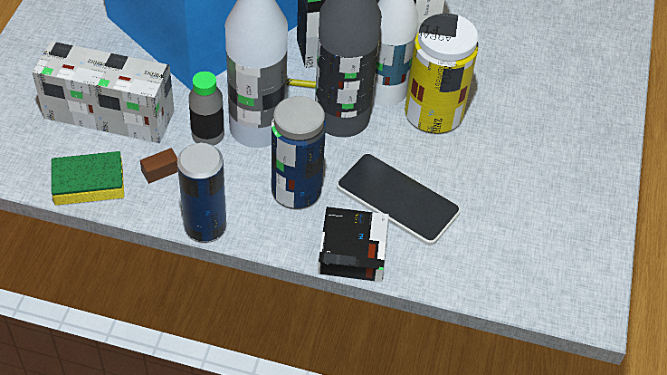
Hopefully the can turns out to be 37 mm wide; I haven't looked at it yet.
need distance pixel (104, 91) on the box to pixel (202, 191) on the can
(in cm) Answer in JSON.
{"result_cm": 22.5}

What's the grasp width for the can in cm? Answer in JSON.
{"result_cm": 5.2}

